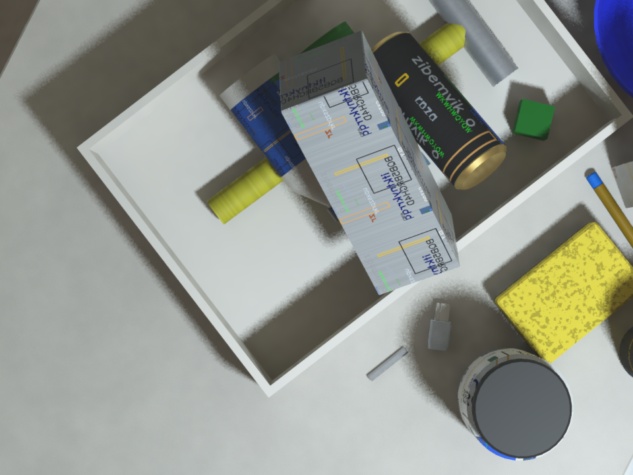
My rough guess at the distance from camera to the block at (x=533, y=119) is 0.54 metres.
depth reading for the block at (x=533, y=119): 1.71 metres.
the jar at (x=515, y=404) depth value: 1.6 metres.
